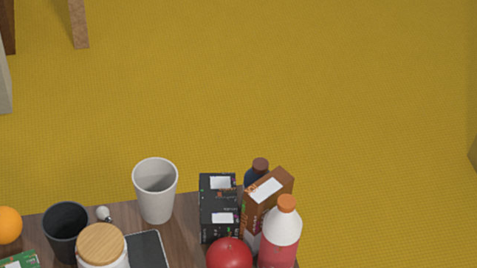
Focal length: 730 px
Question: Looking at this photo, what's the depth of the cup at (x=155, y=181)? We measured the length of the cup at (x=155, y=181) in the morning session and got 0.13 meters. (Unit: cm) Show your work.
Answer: Actual span = 13.0 cm (as stated)
Opposite edges: (154, 157), (154, 224)
Span in pixels = 224 - 157 = 67 px
Distance from the camera = focal length · actual span / span in pixels = 730 · 13.0 / 67 = 141.6 cm
